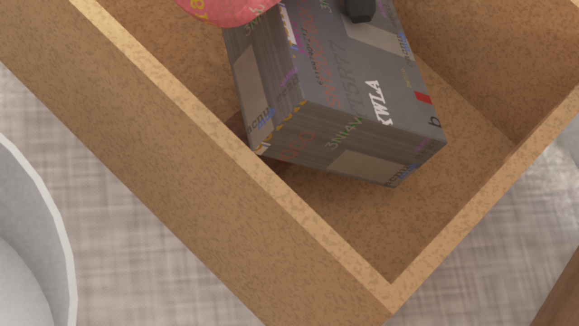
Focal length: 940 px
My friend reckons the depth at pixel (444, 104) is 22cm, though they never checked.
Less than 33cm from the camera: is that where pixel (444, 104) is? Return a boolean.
False
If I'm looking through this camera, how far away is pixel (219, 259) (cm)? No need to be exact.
Roughly 47cm from the viewpoint.
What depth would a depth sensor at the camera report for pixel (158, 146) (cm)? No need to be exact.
Close to 44cm.
